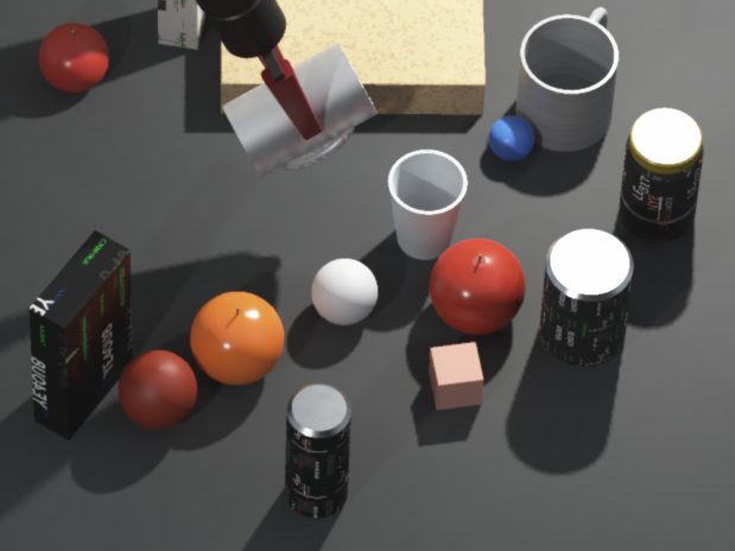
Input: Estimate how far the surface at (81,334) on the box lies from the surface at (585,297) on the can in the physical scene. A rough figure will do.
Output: 0.4 metres
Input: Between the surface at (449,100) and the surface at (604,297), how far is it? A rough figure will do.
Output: 0.3 metres
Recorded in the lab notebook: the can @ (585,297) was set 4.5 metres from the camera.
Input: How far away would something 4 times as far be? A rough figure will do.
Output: 18 metres
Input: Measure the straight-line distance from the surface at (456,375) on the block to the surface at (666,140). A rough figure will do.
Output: 0.3 metres
